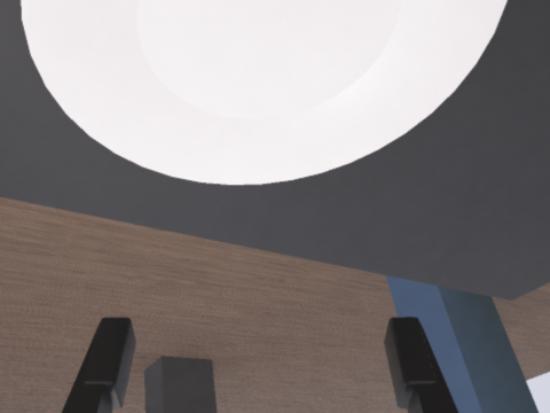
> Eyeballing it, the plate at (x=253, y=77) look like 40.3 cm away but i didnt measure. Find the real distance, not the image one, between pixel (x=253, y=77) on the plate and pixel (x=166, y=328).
243.6 cm
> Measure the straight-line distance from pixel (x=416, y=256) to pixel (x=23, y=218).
148.3 cm
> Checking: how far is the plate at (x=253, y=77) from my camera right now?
31.9 cm
